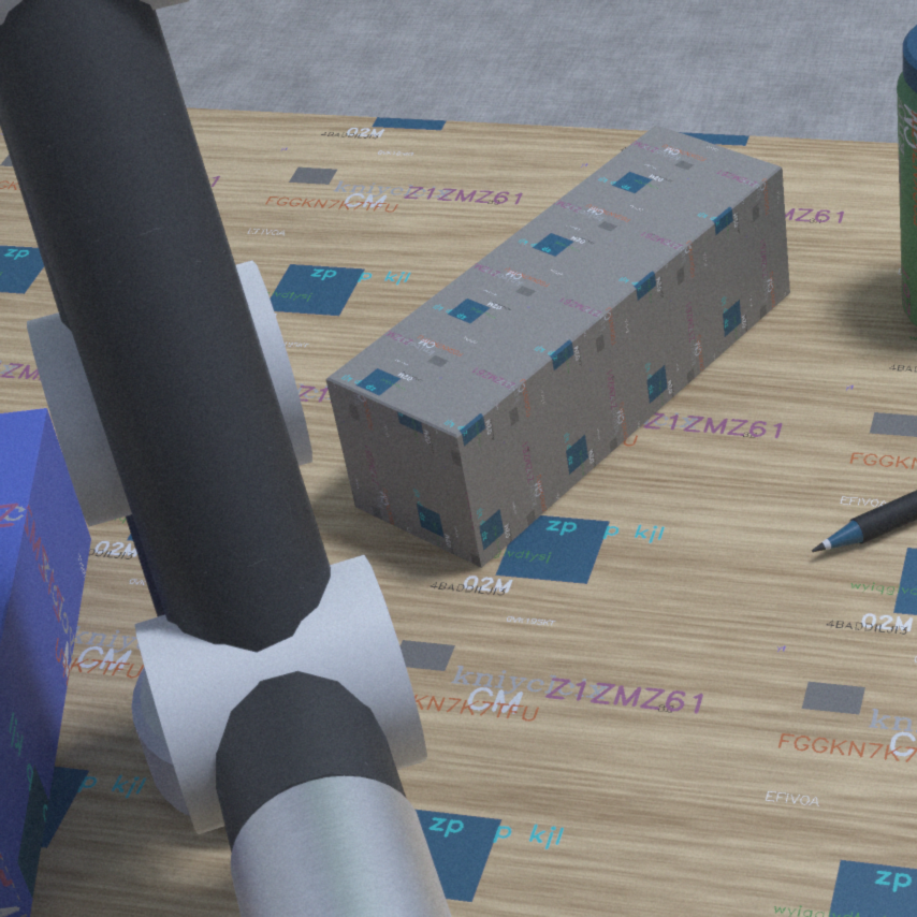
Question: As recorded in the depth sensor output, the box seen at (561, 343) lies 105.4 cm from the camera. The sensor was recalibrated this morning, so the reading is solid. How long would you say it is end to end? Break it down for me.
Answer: Depth ≈ 105.4 cm, as given
Edge pixels: (363, 509), (757, 159)
Apparent span = √((757 - 363)² + (509 - 159)²) = 527 px
Focal length ≈ 2270 px
Physical span = depth × apparent span / focal length = 105.4 × 527 / 2270 = 24.5 cm
